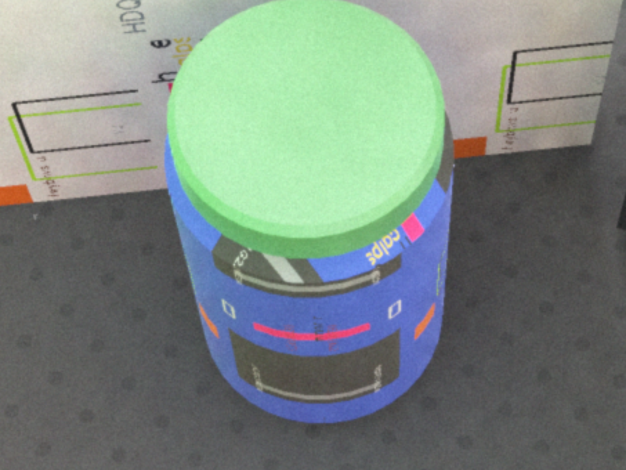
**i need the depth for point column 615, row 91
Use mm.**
Approx. 527 millimetres

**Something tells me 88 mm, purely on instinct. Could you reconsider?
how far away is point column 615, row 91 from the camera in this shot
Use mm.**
Approx. 527 millimetres

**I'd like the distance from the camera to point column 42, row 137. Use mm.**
Approx. 483 millimetres

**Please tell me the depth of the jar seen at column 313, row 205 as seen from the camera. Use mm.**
Approx. 377 millimetres

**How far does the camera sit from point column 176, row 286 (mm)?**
Approx. 503 millimetres

